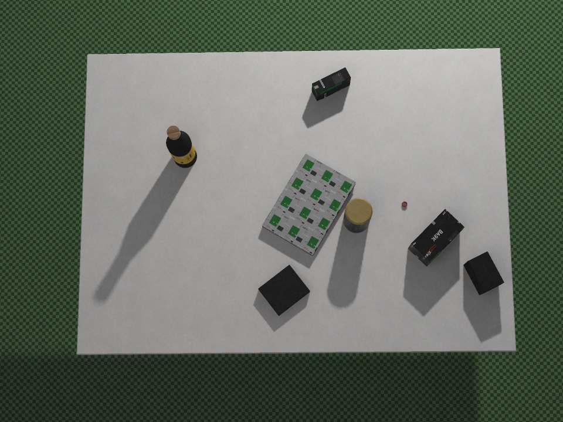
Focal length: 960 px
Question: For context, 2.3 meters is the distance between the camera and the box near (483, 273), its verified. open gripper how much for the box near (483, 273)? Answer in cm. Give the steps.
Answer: Depth ≈ 230.0 cm (from the question)
Edges: (471, 279), (495, 266)
Span in the image = sqrt((495 - 471)^2 + (279 - 266)^2) = 27 px
Actual span = depth * span in the image / focal length = 230.0 * 27 / 960 = 6.5 cm
